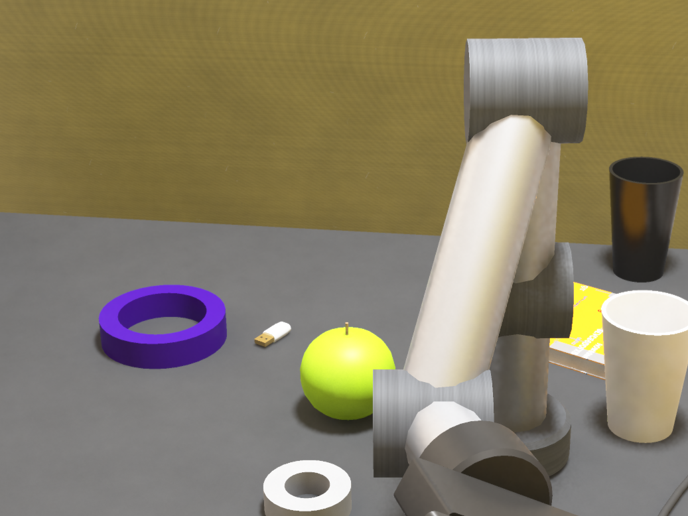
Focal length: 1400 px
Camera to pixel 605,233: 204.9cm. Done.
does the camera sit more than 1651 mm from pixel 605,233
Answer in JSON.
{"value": true}
